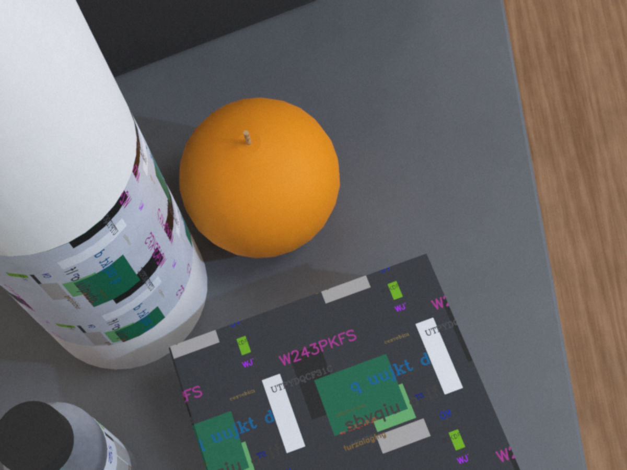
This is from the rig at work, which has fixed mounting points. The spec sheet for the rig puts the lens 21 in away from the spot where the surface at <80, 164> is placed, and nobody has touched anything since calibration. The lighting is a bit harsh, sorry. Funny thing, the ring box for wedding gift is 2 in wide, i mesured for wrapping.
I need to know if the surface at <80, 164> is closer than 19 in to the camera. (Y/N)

N.

